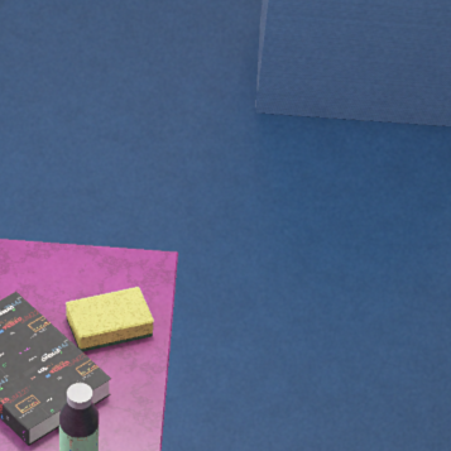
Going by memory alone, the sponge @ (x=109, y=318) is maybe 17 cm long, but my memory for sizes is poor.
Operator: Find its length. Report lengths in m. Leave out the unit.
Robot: 0.11
